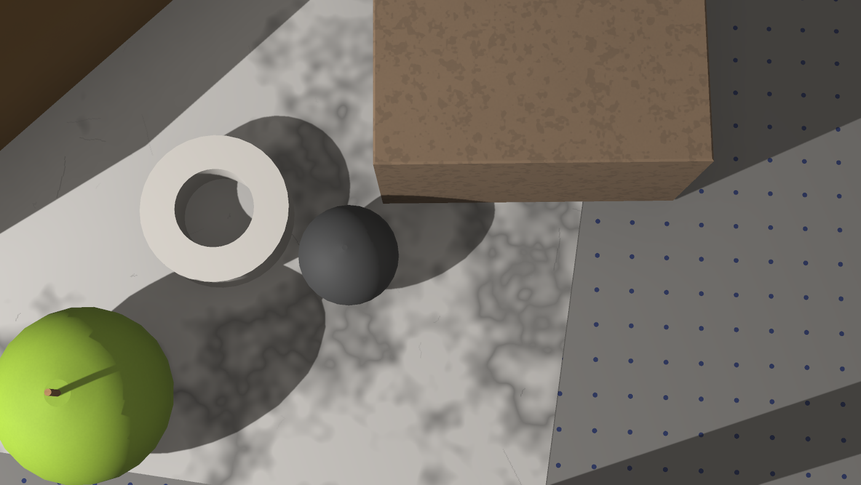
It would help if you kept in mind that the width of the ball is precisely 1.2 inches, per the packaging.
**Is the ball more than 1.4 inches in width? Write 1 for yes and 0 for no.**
0

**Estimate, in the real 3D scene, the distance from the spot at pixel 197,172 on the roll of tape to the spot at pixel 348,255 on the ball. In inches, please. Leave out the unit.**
2.4

